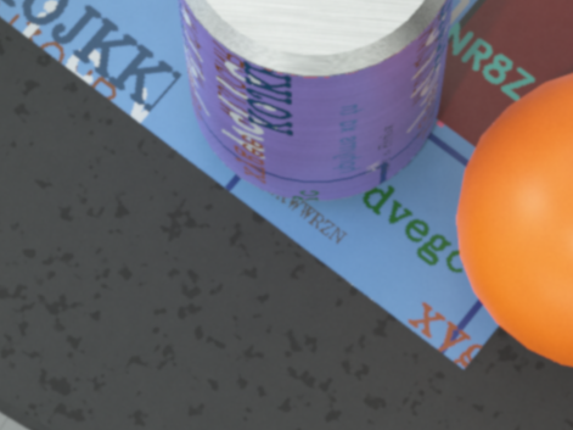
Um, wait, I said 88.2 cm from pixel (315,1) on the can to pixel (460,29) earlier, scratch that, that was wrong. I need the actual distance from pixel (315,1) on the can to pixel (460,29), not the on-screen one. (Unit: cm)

12.4 cm.

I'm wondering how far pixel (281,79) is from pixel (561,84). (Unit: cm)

8.5 cm.

